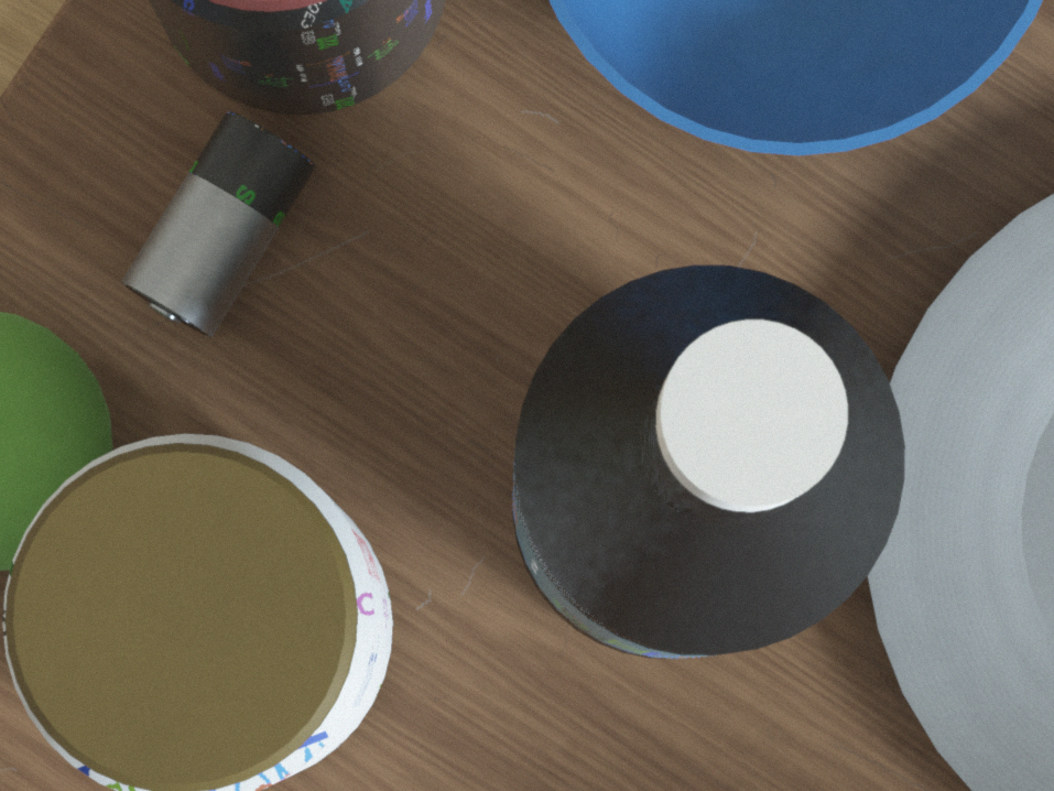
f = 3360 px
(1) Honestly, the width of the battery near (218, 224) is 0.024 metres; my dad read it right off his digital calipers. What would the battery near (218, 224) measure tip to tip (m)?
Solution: Roughly 0.048 metres.
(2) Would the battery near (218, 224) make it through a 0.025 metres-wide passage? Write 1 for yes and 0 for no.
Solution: 1
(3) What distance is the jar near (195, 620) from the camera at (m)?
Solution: Roughly 0.642 metres.
